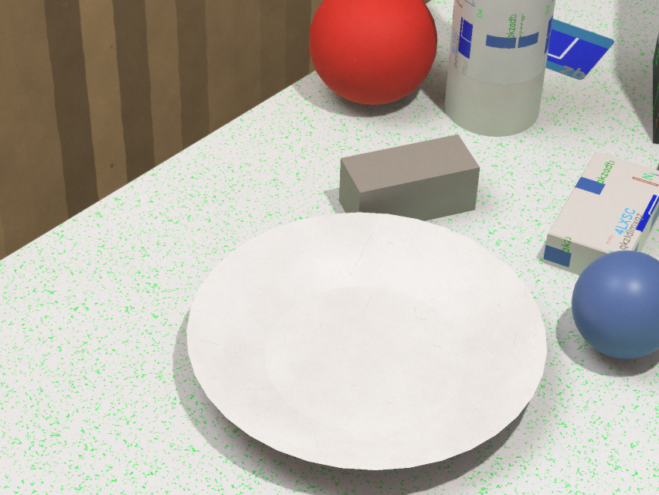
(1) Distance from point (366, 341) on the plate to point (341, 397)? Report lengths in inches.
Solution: 1.7
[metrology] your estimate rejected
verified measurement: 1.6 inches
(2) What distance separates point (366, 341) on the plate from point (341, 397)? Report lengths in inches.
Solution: 1.6
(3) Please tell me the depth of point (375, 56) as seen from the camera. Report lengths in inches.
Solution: 35.4
